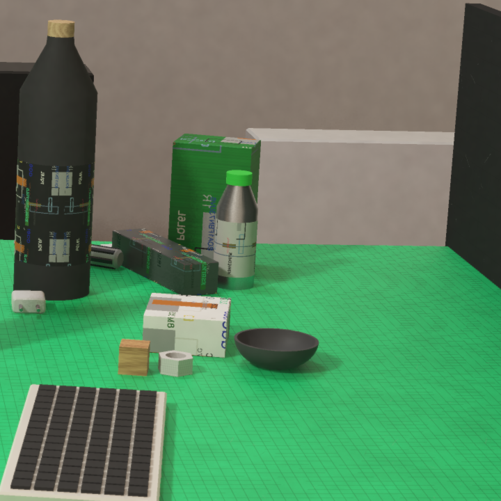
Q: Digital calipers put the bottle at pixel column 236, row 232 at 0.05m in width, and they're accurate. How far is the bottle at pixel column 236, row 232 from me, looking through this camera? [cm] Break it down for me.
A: True size = 5.0 cm, as given
Edges: (215, 228), (256, 231)
Apparent size = √((256 - 215)² + (231 - 228)²) = 41 px
Focal length ≈ 2010 px
Depth = focal length · true size / apparent size = 2010 · 5.0 / 41 = 245.1 cm
